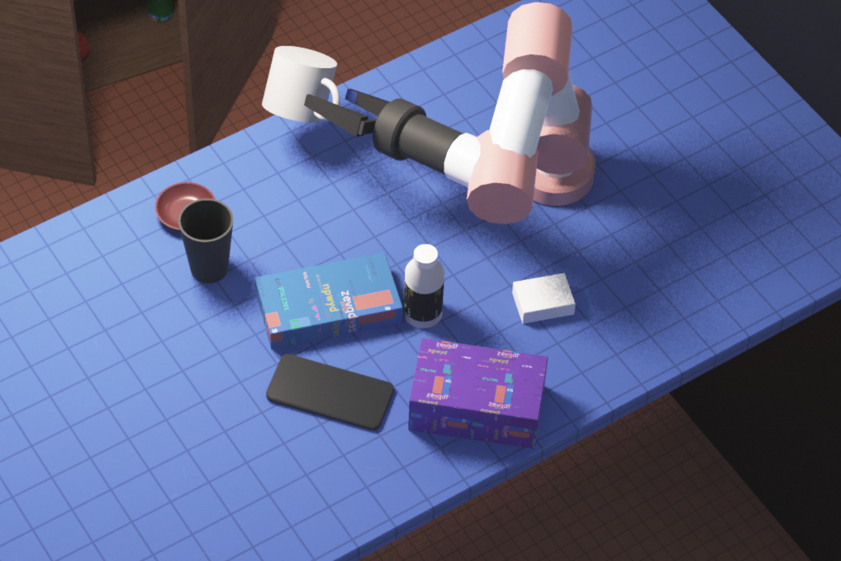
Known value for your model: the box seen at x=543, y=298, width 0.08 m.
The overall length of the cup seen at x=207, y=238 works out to 0.12 m.
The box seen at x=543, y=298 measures 0.08 m across.
